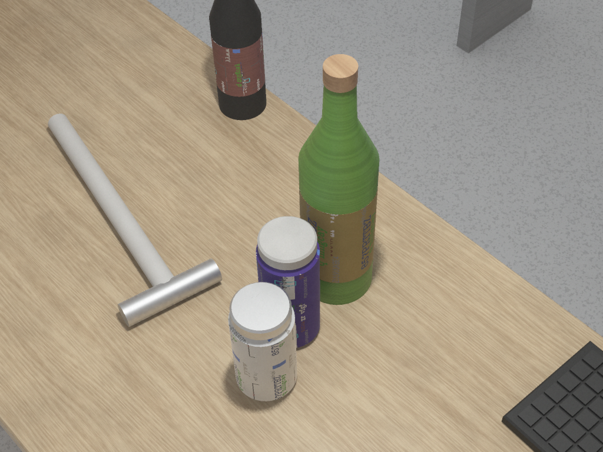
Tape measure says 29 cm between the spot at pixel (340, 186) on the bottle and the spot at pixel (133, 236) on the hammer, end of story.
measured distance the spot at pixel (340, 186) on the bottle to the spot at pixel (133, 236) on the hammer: 29 cm
